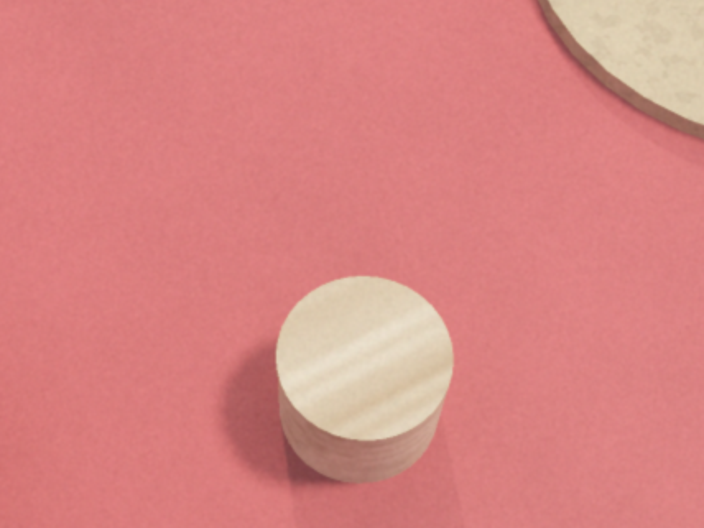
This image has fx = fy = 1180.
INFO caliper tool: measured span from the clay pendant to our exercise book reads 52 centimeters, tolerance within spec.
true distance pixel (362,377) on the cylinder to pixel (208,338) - 4 centimeters
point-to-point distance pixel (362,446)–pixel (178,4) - 10 centimeters
